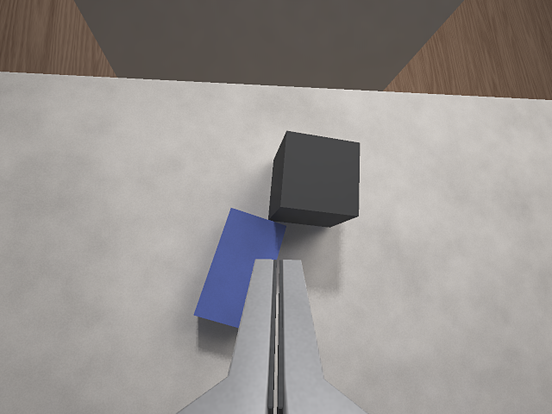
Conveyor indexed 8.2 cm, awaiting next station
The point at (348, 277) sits 21.7 cm from the camera.
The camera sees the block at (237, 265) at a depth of 18 cm.
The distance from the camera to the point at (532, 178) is 26.9 cm.
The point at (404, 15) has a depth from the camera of 60.9 cm.
